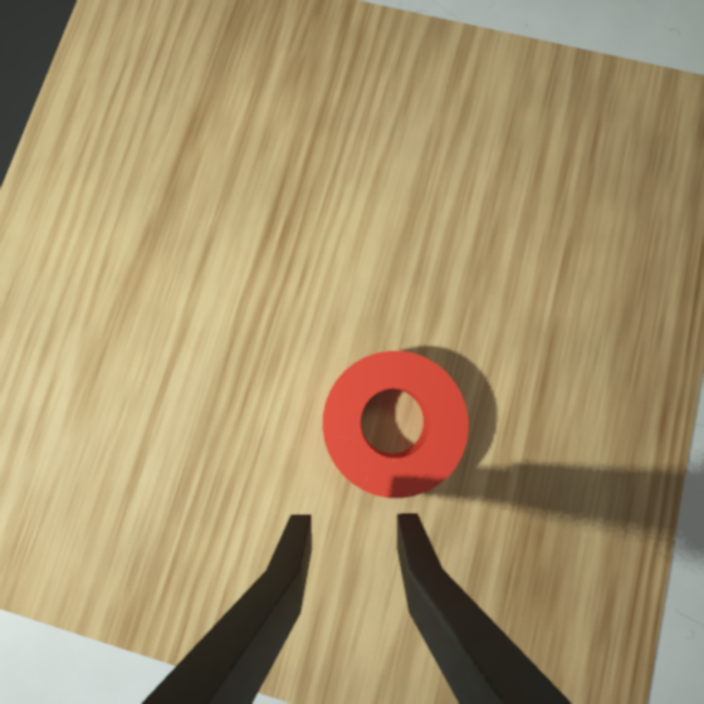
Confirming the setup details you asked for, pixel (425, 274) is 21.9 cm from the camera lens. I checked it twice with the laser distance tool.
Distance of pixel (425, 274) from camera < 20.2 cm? No.
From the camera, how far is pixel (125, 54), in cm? Approximately 24.1 cm.
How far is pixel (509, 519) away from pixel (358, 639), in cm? Approximately 9.7 cm.
